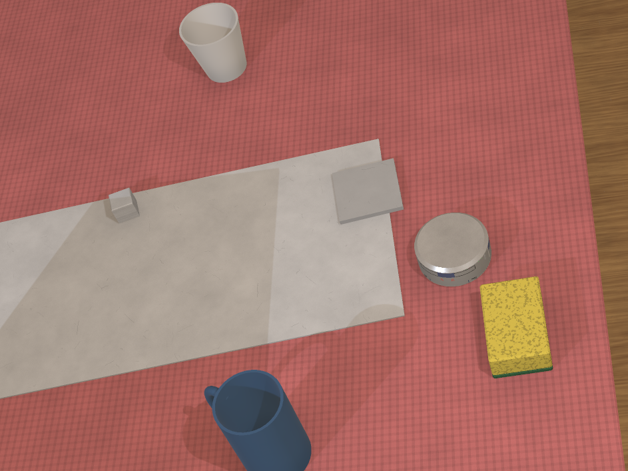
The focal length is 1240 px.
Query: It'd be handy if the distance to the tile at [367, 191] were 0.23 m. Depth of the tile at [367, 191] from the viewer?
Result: 1.5 m
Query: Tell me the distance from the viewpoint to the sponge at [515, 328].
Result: 1.3 m
